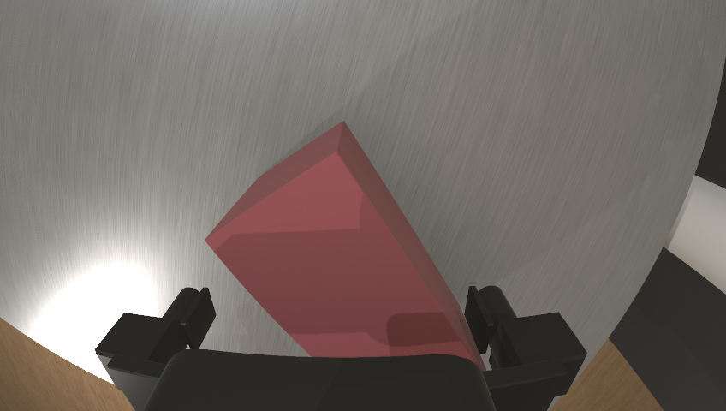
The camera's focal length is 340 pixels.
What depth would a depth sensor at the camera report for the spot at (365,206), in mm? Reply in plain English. I'd estimate 75 mm.
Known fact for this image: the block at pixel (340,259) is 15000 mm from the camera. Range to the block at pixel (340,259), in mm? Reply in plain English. Roughly 80 mm. The 15000 mm figure must have the wrong number or unit.
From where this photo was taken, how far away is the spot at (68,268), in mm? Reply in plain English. About 142 mm.
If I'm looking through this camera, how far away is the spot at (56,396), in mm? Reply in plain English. 1154 mm, roughly.
